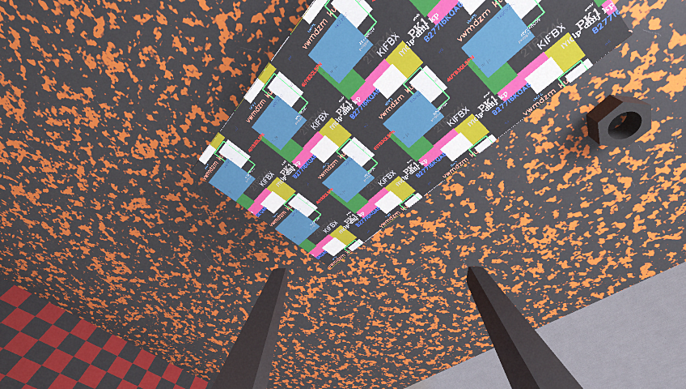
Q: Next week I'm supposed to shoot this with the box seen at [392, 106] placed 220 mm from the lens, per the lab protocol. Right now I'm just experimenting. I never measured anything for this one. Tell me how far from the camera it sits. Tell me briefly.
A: The camera is 223 mm from the box seen at [392, 106].
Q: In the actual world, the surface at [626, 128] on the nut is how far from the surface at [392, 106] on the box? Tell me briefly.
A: Just about 230 mm.
